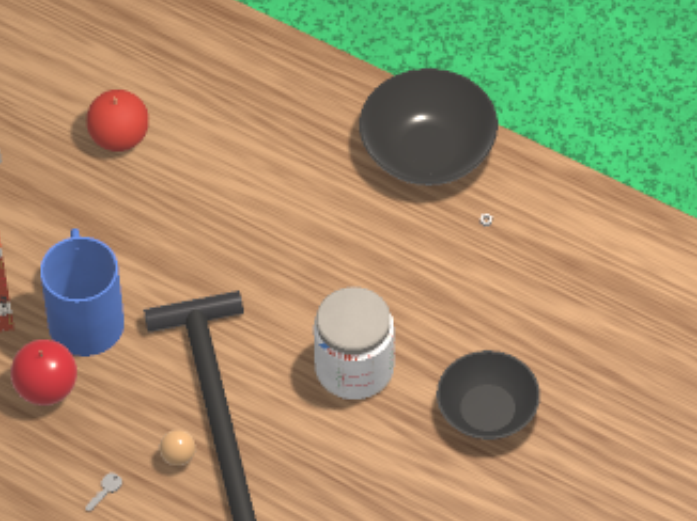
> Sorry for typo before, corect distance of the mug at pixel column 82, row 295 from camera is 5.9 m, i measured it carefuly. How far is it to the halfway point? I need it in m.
2.95 m
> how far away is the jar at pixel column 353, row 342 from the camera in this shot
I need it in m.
Approx. 5.68 m
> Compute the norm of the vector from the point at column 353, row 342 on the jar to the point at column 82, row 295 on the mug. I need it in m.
Approx. 0.47 m
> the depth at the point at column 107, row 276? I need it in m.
Approx. 5.84 m
